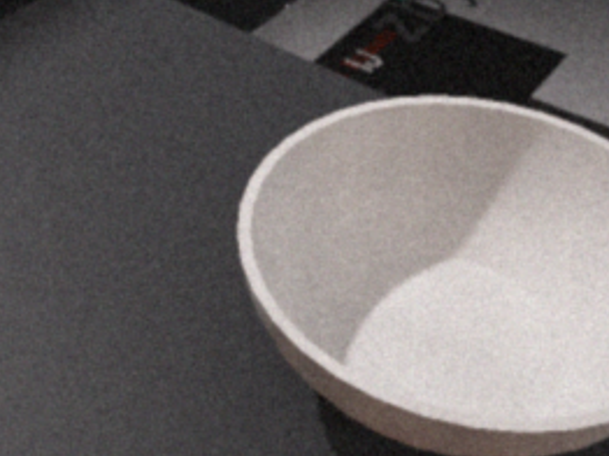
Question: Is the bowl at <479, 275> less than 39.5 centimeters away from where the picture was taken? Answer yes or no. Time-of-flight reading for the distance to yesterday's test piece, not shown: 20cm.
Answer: Yes

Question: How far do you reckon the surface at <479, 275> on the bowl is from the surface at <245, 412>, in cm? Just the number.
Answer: 8.1

